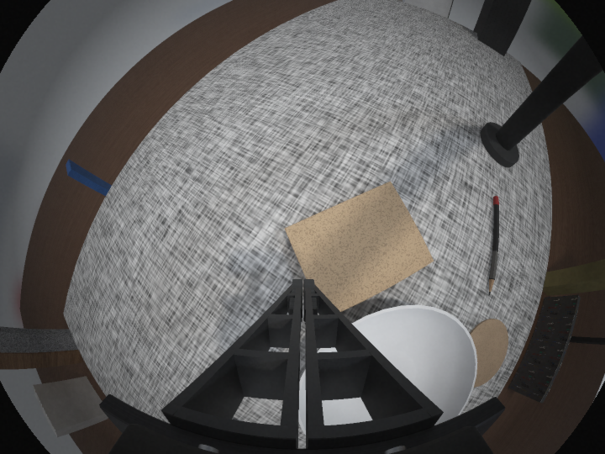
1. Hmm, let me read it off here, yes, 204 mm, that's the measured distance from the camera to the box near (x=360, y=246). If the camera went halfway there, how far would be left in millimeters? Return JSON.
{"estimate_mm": 102}
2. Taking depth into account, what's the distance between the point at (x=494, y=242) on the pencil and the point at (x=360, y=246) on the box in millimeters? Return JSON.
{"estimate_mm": 208}
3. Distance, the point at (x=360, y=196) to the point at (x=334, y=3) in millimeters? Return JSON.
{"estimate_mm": 848}
